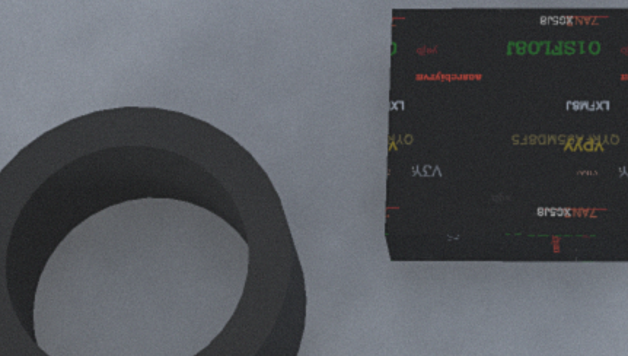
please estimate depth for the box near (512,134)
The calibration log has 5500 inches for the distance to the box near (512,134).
About 38.7 inches, going by the photo. Is 5500 inches a typo?
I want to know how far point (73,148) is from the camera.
Estimated at 38.3 inches.
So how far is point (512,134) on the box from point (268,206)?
I get 3.3 inches.
